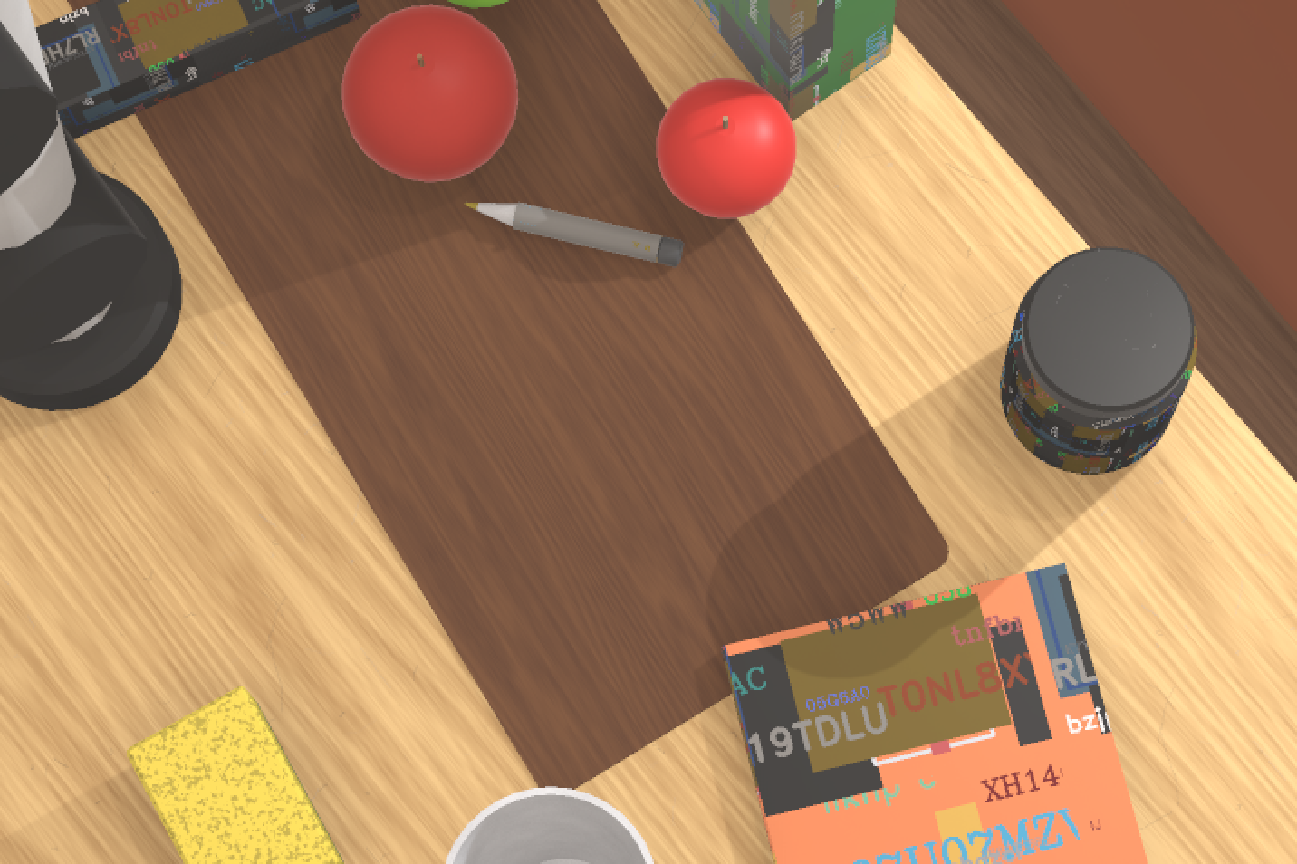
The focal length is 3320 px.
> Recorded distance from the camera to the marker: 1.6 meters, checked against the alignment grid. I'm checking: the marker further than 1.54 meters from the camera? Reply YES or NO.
YES
